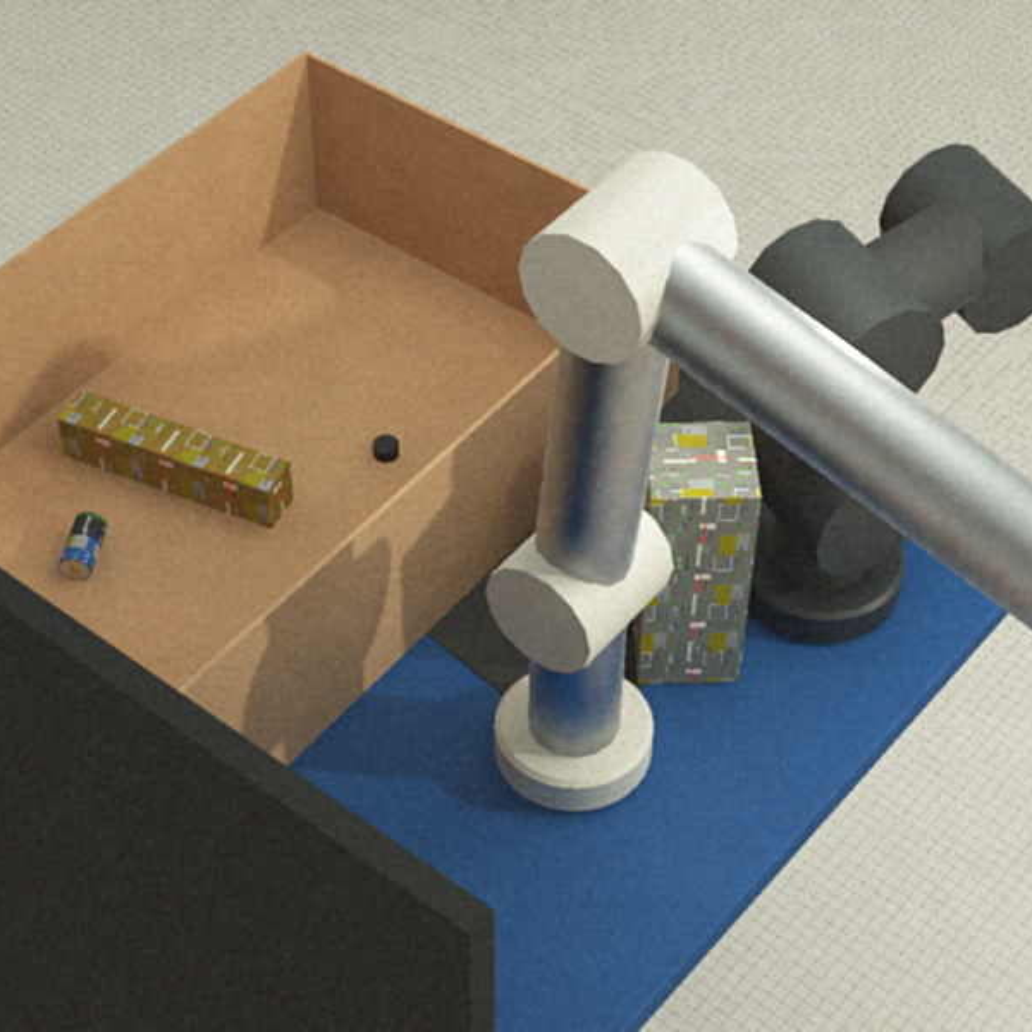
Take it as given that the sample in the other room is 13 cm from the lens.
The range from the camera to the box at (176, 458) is 184 cm.
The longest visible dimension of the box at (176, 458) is 20 cm.
